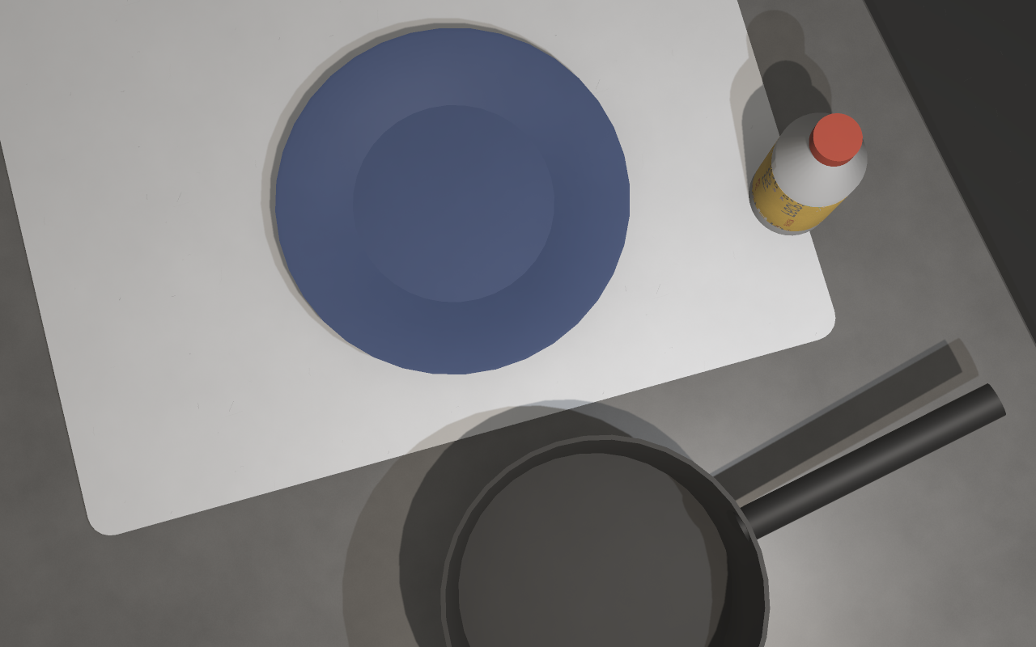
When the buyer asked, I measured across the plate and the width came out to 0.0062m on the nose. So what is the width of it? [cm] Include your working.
0.0062m can't be right, so I'll go by the picture.
Distance ≈ 97.6 cm
Opposite edges: (275, 201), (629, 201)
Apparent size = 629 - 275 = 354 px
Focal length ≈ 1390 px
Real size = distance · apparent size / focal length = 97.6 · 354 / 1390 = 24.9 cm
